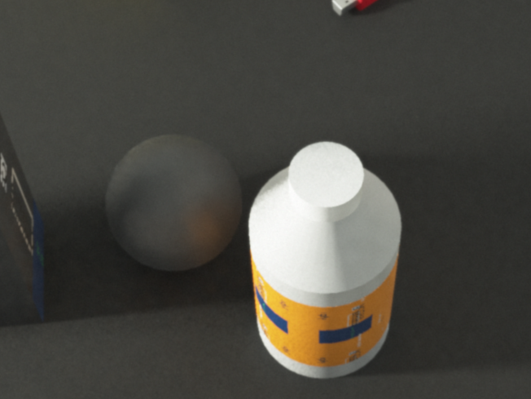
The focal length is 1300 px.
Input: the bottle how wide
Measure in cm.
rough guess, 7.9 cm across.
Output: Measured across, the bottle comes to 6.2 cm.
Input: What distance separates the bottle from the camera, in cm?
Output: The camera sees the bottle at a depth of 53.3 cm.
